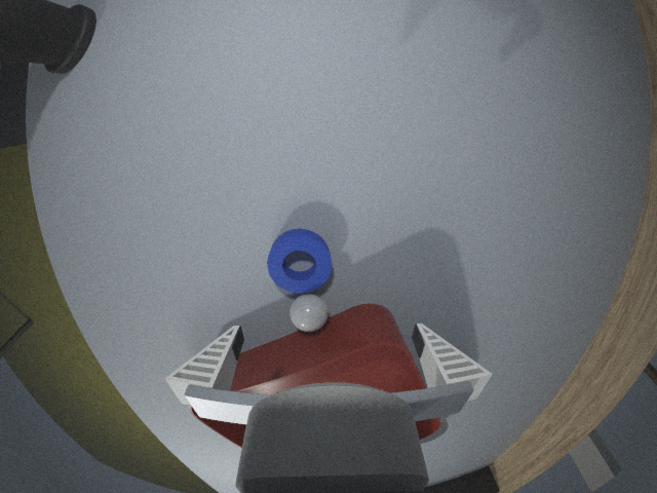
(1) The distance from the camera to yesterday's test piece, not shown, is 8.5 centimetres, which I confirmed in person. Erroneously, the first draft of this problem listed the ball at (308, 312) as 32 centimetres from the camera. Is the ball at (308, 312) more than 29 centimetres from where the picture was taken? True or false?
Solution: False
